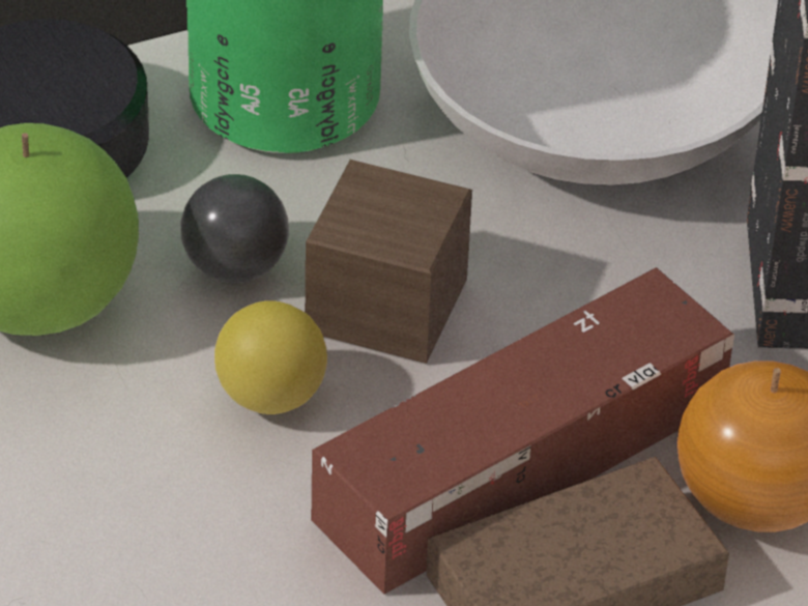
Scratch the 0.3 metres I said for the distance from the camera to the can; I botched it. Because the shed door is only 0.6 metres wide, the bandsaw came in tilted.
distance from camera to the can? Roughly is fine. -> Approximately 1.4 metres.
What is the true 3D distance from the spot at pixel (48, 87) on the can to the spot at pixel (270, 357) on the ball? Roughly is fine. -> I'd say 0.2 metres.
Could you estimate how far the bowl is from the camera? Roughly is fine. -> It's roughly 1.4 metres from the lens.
